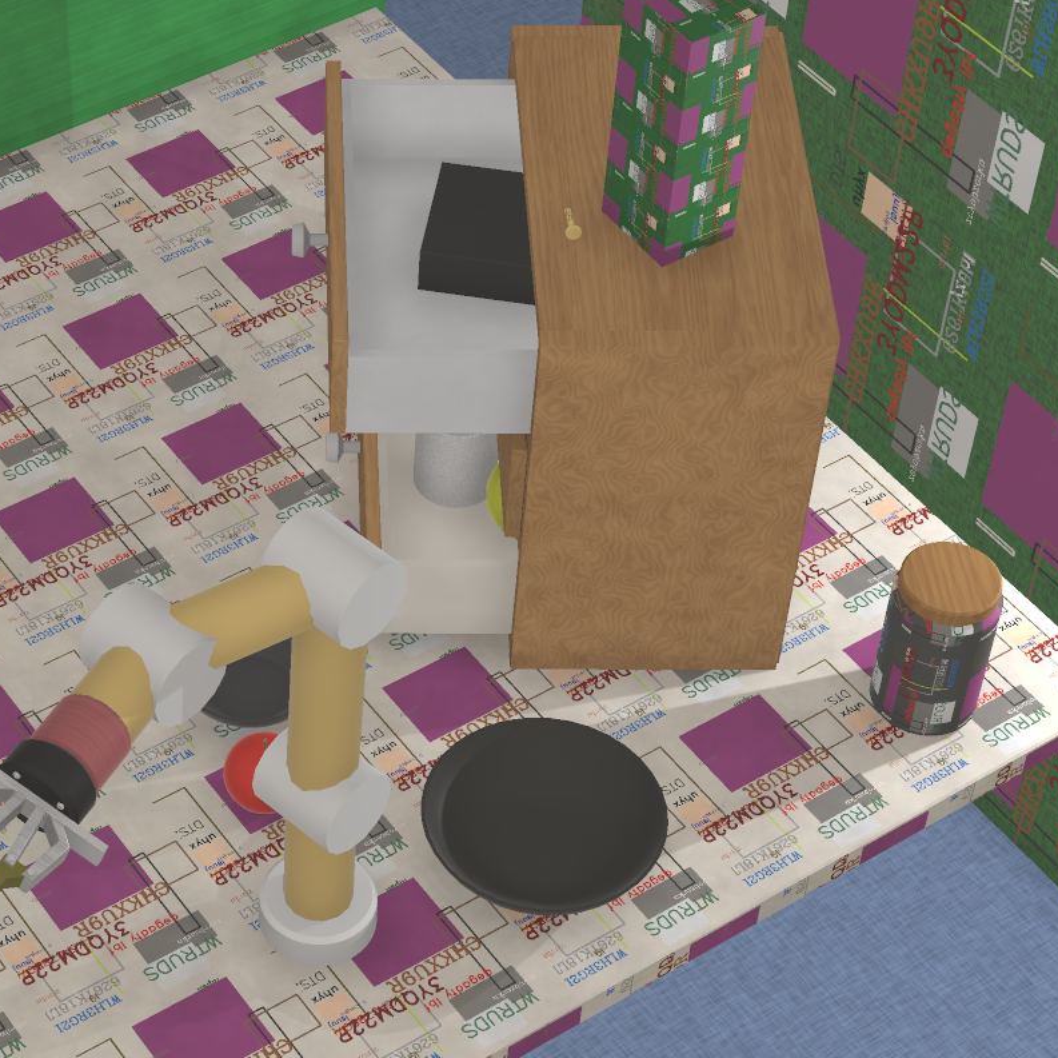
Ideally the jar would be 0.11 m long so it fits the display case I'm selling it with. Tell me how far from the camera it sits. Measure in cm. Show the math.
True size ≈ 15.9 cm
Edge pixels: (913, 733), (960, 543)
Size in pixels = √((960 - 913)² + (733 - 543)²) = 196 px
Focal length ≈ 3090 px
Depth = focal length · true size / size in pixels = 3090 · 15.9 / 196 = 250.7 cm
